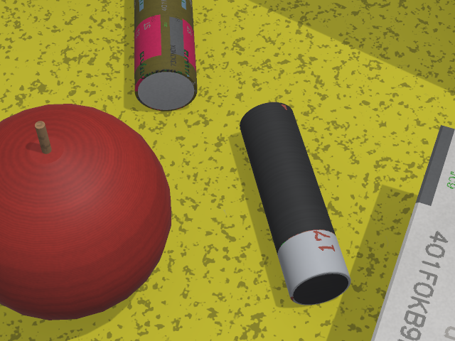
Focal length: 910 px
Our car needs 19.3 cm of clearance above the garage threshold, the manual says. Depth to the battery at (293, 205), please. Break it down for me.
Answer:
True span ≈ 1.8 cm
Edge pixels: (265, 212), (320, 193)
Span in pixels = √((320 − 265)² + (212 − 193)²) = 58 px
Distance from the camera = focal length × true span ÷ span in pixels = 910 × 1.8 ÷ 58 = 28.2 cm
